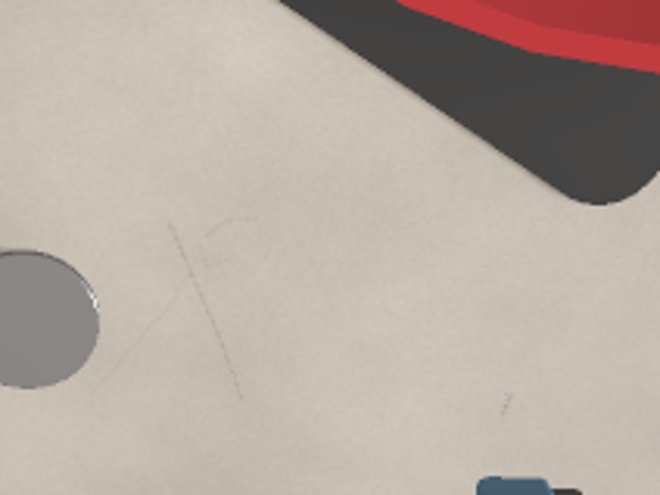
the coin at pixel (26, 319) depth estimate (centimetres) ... 20.1
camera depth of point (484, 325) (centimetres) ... 21.3
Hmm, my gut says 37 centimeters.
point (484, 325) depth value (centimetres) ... 21.3
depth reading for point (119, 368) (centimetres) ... 20.9
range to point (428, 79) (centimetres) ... 19.6
